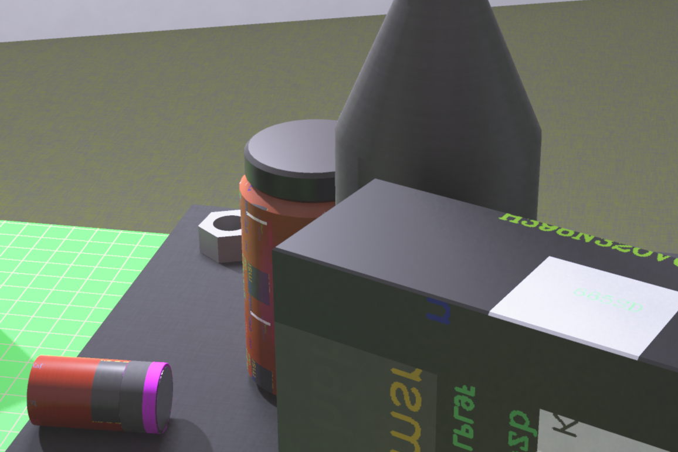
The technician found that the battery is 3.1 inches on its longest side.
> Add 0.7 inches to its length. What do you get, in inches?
3.8 inches
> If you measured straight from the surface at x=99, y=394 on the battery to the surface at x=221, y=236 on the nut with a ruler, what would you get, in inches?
8.3 inches
